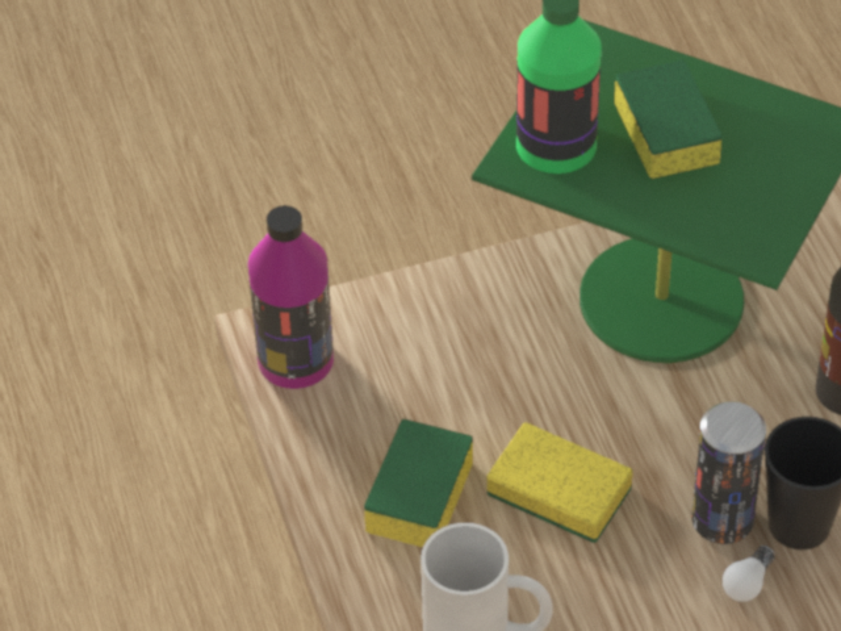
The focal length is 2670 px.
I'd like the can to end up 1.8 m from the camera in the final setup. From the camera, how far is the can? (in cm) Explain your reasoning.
True span ≈ 5.2 cm
Opposite edges: (696, 469), (760, 477)
Span in the image = √((760 - 696)² + (477 - 469)²) = 64 px
Depth = focal length × true span / span in the image = 2670 × 5.2 / 64 = 216.9 cm
